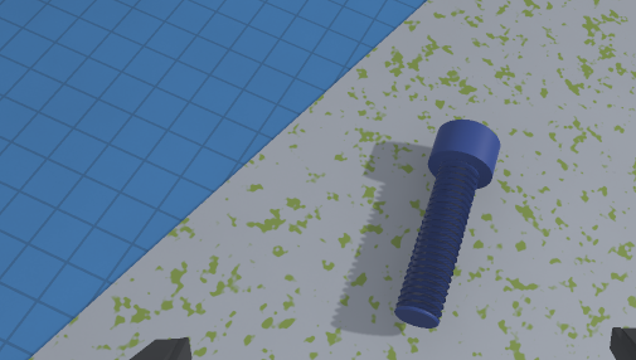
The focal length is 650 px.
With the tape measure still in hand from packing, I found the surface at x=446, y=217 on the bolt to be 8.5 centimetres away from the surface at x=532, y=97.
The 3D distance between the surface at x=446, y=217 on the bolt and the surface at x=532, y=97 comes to 8.5 centimetres.
